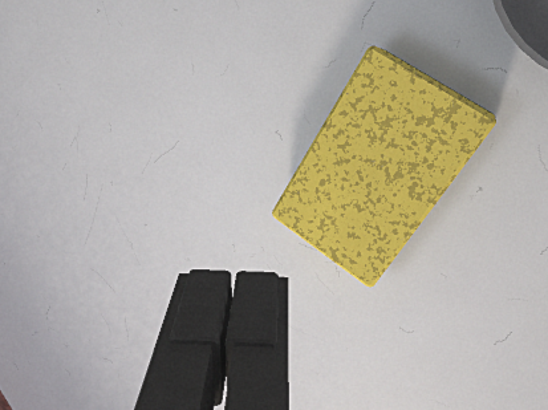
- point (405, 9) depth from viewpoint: 0.249 m
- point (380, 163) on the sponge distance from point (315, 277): 0.097 m
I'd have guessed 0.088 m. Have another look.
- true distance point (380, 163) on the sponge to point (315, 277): 0.097 m
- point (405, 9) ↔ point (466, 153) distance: 0.086 m
